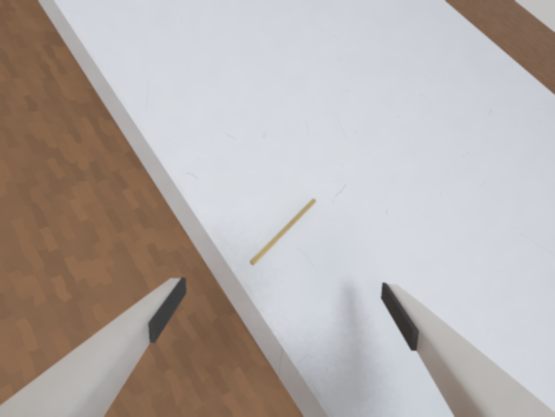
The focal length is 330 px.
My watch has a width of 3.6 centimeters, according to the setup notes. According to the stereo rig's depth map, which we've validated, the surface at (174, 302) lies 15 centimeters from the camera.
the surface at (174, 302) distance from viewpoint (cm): 15
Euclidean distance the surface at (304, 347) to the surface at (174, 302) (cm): 8.2
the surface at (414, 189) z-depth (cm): 30.1
